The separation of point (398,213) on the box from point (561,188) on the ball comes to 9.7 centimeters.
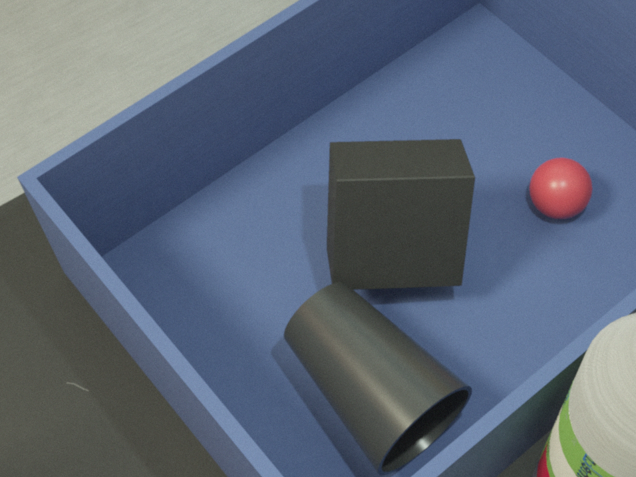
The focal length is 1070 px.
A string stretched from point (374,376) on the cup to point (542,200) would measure 14.2 centimeters.
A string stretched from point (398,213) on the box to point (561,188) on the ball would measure 9.7 centimeters.
